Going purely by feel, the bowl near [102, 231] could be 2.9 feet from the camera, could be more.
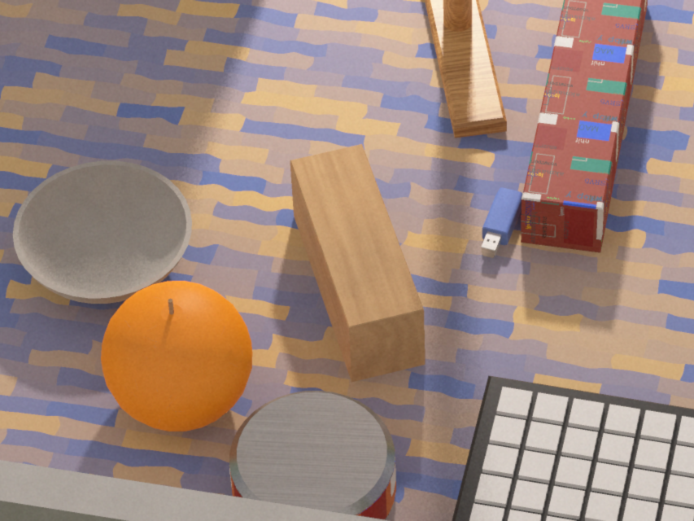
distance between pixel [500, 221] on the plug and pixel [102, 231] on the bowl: 0.7 feet.
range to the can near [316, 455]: 5.3 feet.
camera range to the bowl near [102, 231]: 5.8 feet.
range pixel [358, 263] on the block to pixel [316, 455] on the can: 0.4 feet.
